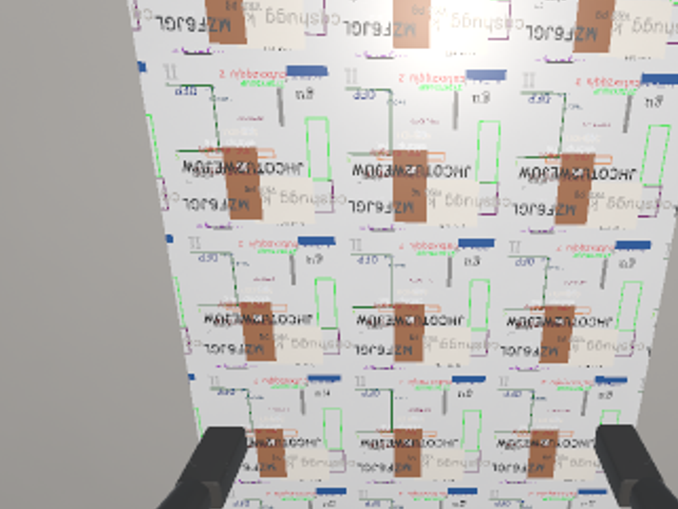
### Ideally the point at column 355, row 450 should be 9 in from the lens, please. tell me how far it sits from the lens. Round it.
11 in from the camera.

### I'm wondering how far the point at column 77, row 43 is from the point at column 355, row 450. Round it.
approx 8 in

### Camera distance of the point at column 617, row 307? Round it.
It's 9 in away.

